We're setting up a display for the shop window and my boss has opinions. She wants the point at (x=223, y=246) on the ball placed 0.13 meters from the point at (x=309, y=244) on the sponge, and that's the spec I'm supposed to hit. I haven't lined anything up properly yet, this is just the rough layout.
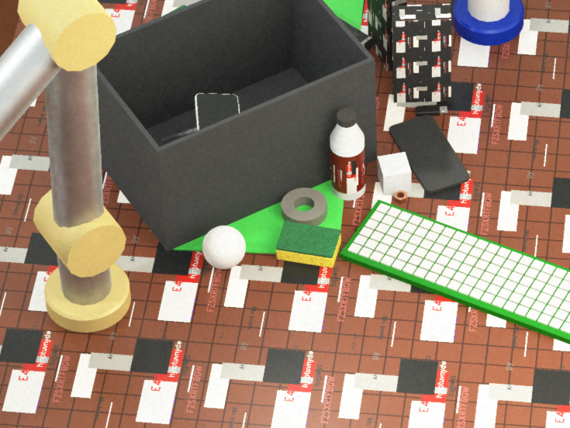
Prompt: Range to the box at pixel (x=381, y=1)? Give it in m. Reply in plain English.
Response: I'd estimate 4.79 meters.

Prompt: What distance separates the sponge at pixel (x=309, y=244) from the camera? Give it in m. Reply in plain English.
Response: Depth: 4.58 meters.

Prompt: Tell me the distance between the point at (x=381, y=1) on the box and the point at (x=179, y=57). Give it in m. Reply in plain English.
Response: 0.34 meters or so.

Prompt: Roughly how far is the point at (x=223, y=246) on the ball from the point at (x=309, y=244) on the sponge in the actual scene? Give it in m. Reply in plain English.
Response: About 0.14 meters apart.

